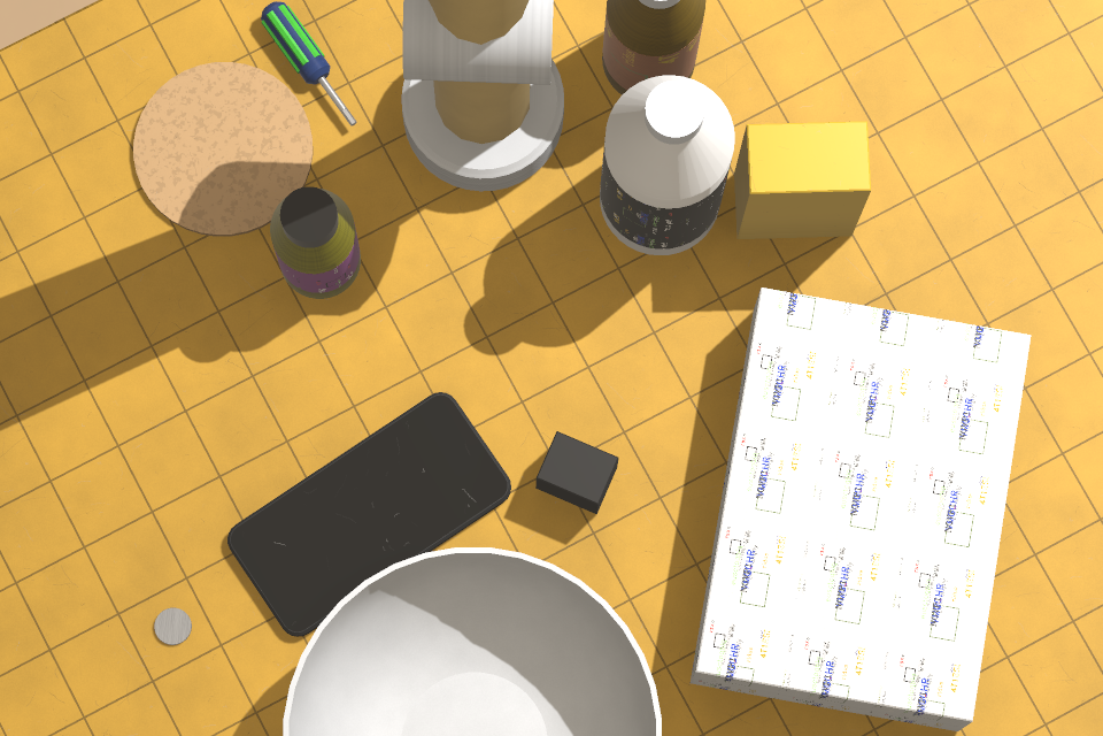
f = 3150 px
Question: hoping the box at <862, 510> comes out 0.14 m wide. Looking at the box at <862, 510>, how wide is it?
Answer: around 0.15 m

